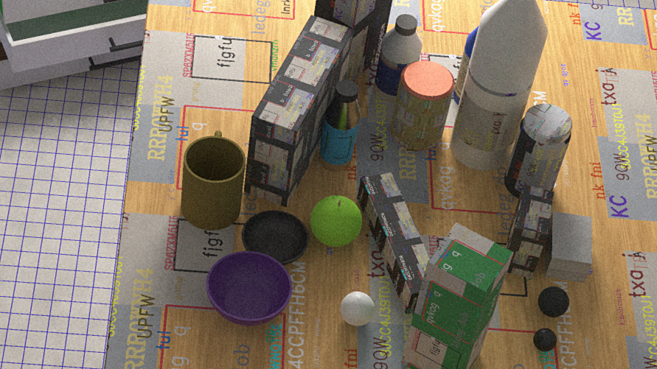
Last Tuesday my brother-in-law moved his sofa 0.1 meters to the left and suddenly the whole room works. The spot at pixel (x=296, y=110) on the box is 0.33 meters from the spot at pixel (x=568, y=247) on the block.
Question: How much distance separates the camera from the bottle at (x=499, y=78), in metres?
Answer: 1.68 meters.

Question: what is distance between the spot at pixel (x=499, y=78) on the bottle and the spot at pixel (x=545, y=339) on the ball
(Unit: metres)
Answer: 0.28 meters.

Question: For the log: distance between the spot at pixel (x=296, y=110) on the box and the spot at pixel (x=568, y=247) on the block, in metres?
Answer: 0.33 meters.

